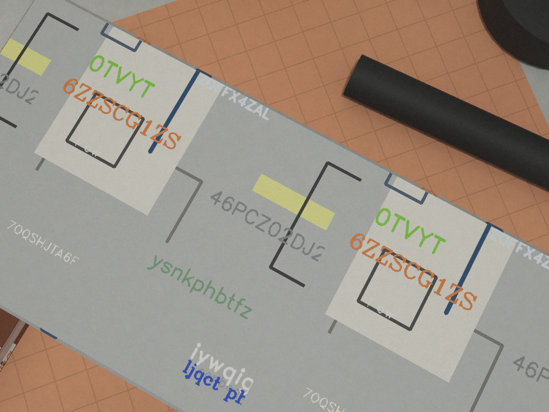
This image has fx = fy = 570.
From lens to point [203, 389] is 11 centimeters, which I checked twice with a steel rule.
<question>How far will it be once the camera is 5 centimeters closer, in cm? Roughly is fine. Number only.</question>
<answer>6</answer>
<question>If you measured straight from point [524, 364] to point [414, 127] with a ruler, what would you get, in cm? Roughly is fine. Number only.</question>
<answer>23</answer>
